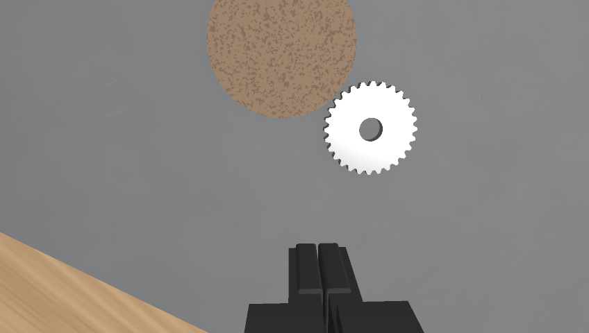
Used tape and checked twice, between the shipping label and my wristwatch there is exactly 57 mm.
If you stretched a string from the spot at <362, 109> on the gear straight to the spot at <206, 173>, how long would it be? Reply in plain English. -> Estimated: 107 mm.
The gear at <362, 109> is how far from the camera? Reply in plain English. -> The camera is 214 mm from the gear at <362, 109>.
